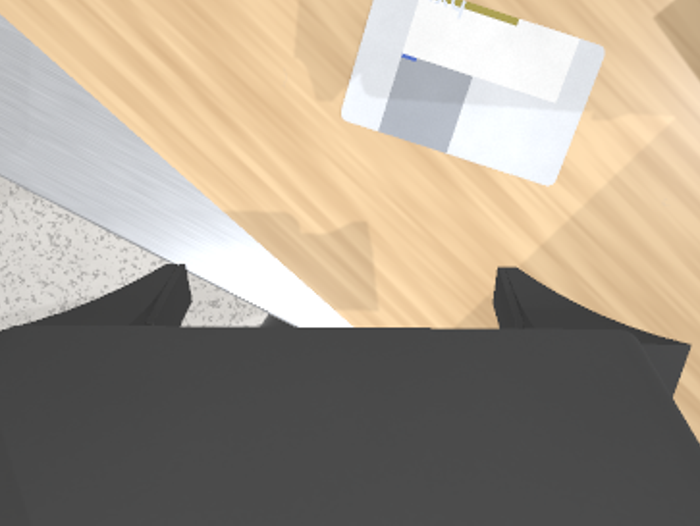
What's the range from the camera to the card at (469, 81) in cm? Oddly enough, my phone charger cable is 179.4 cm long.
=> 20.3 cm.
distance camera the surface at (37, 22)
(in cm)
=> 21.6 cm.
